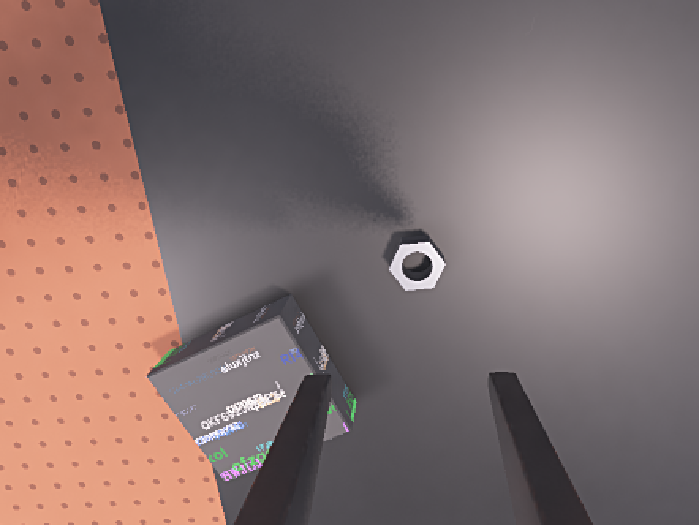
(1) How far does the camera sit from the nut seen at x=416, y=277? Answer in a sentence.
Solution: It's 20.9 centimeters away.
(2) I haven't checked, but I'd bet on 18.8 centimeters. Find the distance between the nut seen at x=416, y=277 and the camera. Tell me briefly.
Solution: Estimated at 20.9 centimeters.
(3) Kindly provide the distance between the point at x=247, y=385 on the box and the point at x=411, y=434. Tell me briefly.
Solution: Roughly 8 centimeters.
